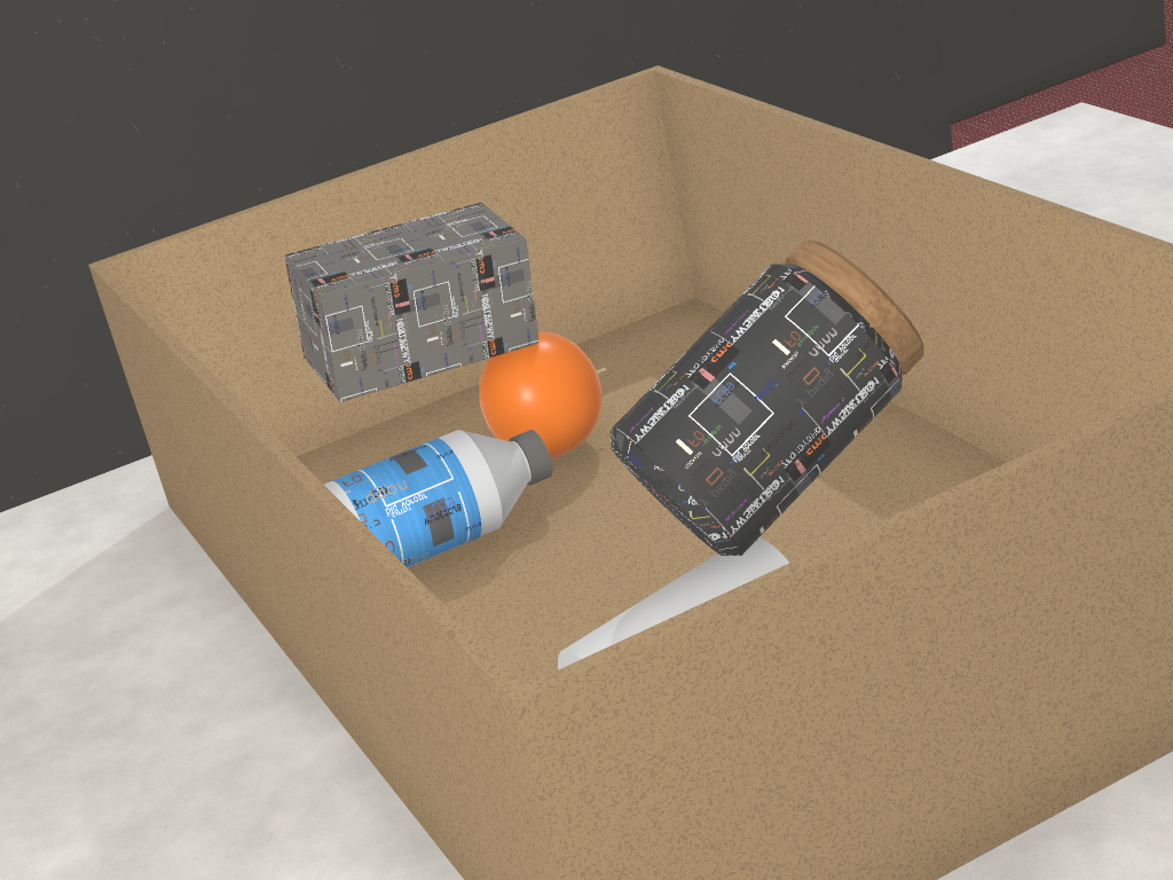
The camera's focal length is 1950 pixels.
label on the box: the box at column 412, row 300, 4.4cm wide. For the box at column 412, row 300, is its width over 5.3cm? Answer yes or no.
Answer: no
